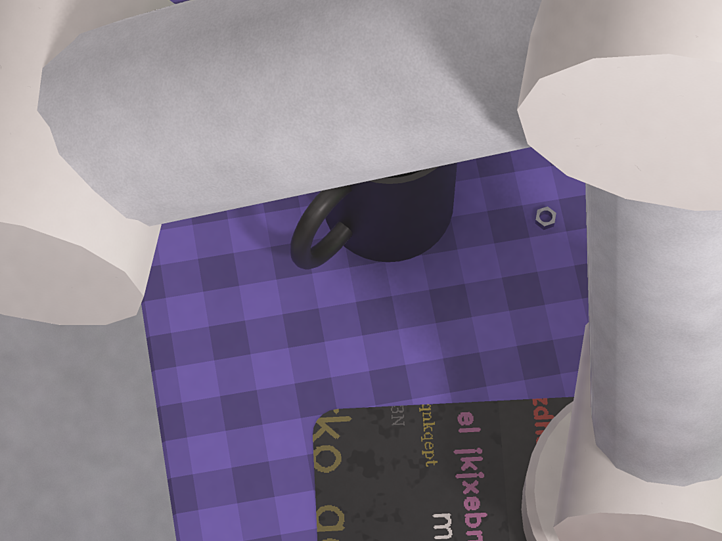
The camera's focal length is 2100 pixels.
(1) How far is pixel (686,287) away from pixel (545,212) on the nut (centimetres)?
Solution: 40.2
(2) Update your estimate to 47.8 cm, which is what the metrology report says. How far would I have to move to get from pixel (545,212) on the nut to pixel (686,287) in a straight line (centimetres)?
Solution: 47.8
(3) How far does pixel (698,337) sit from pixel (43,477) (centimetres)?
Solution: 137.3
